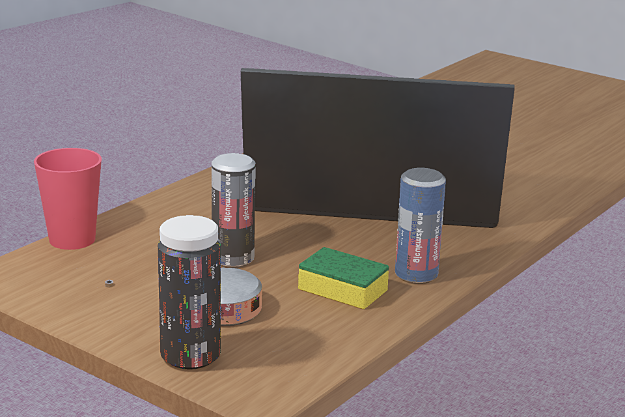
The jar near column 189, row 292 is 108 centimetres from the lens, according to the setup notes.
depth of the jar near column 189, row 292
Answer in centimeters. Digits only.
108
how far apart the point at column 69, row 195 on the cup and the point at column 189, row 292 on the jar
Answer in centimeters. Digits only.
29
